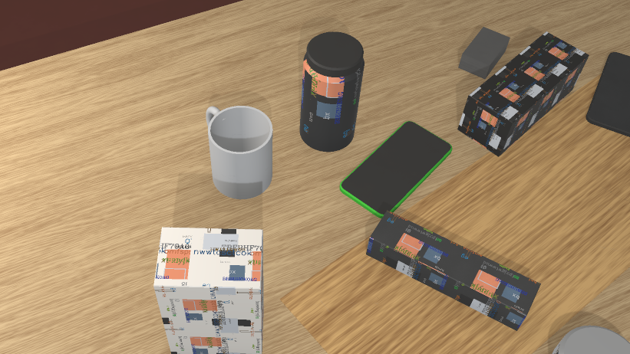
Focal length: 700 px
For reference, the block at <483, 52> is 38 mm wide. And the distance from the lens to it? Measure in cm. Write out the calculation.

True size ≈ 3.8 cm (given)
Endpoints: (470, 43), (497, 61)
Size in the image = √((497 − 470)² + (61 − 43)²) = 32 px
Depth = focal length × true size / size in the image = 700 × 3.8 / 32 = 83.1 cm
